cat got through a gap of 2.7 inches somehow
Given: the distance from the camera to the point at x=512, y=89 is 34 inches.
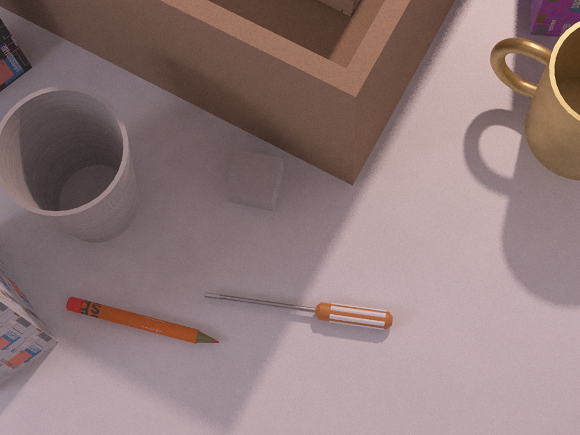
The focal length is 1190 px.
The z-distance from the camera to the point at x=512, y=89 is 34 inches.
